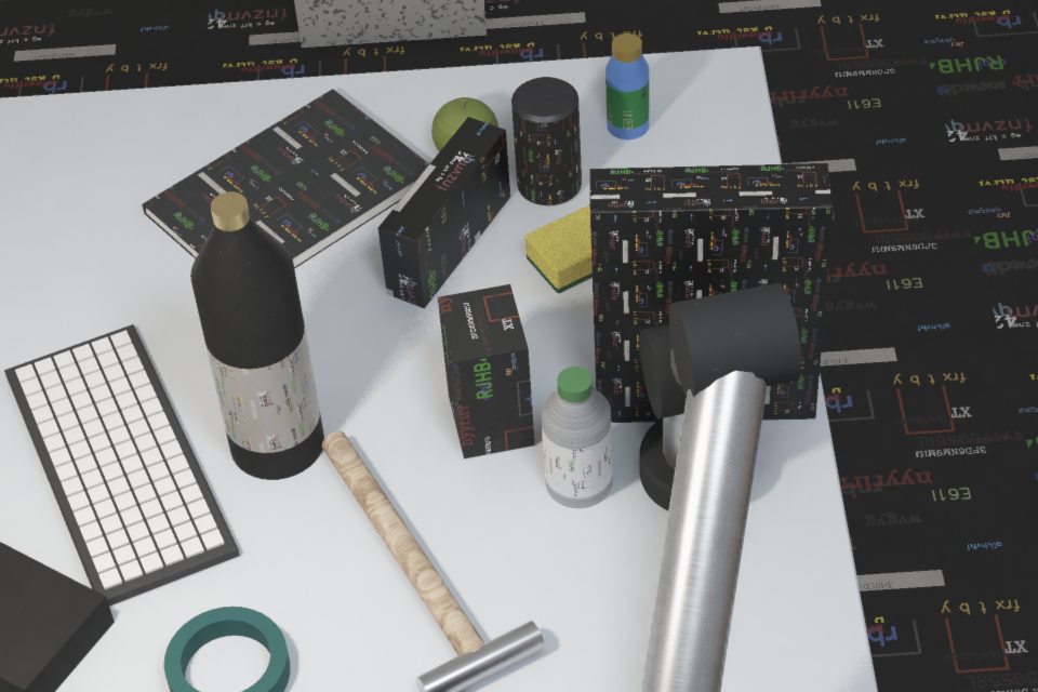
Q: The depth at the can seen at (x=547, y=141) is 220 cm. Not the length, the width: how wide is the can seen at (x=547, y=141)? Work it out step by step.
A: Distance from the camera = 220.0 cm (your figure)
Edge pixels: (515, 142), (580, 139)
Apparent size = sqrt((580 - 515)^2 + (142 - 139)^2) = 65 px
Focal length ≈ 2240 px
Physical size = distance from the camera * apparent size / focal length = 220.0 * 65 / 2240 = 6.4 cm
